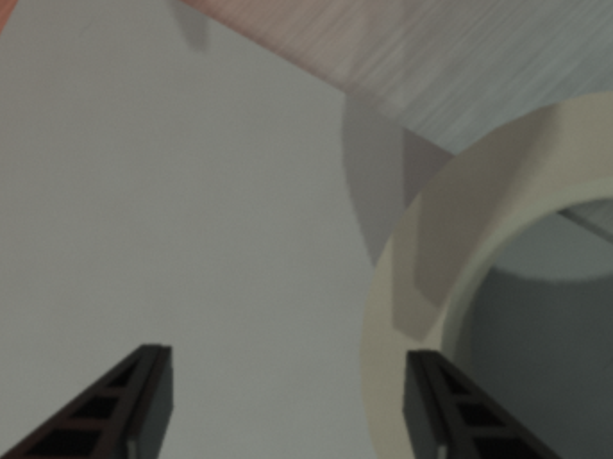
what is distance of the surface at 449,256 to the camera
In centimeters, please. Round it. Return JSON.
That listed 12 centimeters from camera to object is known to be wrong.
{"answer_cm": 15}
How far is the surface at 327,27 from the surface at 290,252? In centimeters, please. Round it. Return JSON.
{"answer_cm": 7}
